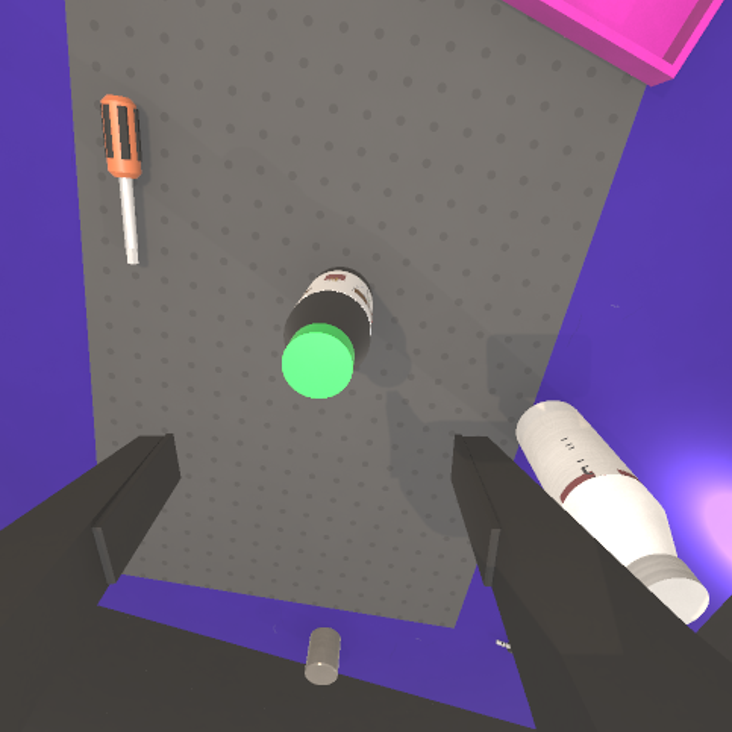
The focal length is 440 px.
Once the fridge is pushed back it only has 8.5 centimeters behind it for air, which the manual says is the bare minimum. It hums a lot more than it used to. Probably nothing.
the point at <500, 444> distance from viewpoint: 33.2 centimeters
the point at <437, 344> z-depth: 30.3 centimeters
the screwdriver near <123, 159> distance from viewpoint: 24.7 centimeters
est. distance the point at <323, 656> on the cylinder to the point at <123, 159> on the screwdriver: 41.3 centimeters
